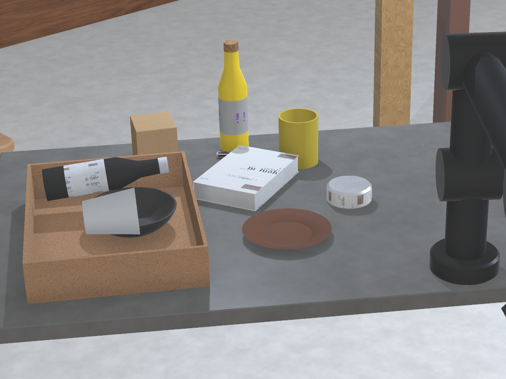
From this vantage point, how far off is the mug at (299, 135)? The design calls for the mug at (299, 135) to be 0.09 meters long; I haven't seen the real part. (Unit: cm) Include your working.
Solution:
Physical span: about 12.7 cm
Opposite edges: (298, 108), (298, 169)
Span in the image = 169 - 108 = 61 px
Focal length: about 1200 px
Depth = focal length * physical span / span in the image = 1200 * 12.7 / 61 = 249.8 cm
